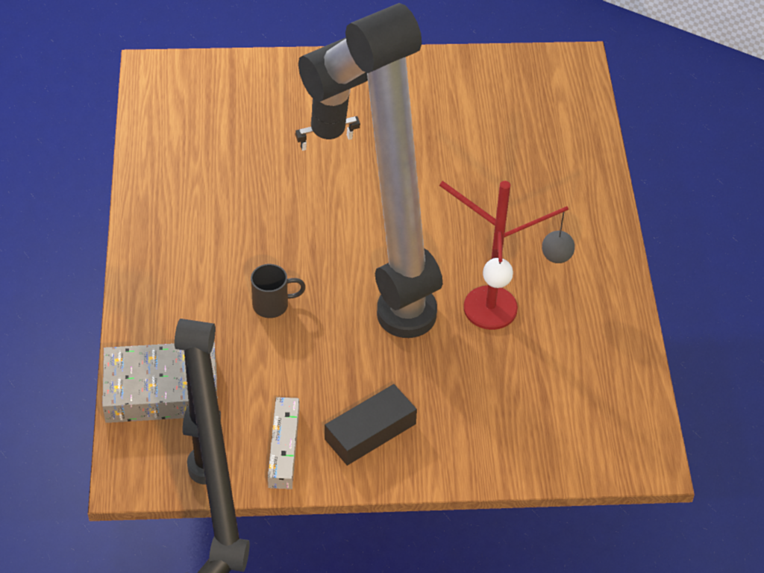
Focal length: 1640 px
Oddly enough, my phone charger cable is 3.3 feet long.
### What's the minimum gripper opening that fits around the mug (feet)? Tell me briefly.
0.3 feet or so.

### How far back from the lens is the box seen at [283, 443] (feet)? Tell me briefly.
Around 10.2 feet.

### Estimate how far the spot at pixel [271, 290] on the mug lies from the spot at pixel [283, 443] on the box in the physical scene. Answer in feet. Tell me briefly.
Estimated: 1.1 feet.

